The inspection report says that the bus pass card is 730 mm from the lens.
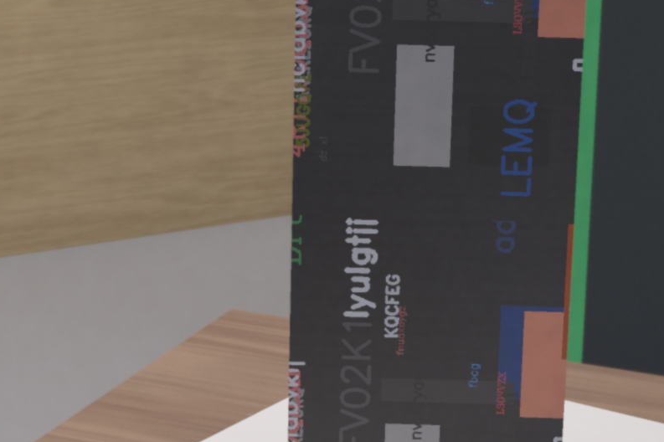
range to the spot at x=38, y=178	3392 mm
